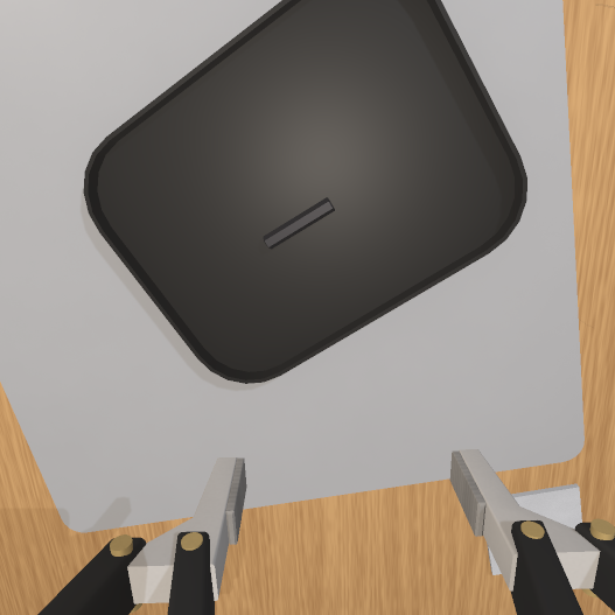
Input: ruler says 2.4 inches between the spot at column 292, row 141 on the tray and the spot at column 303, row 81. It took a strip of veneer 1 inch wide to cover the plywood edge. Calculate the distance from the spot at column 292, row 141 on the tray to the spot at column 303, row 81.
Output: It's 2.4 inches, as stated.
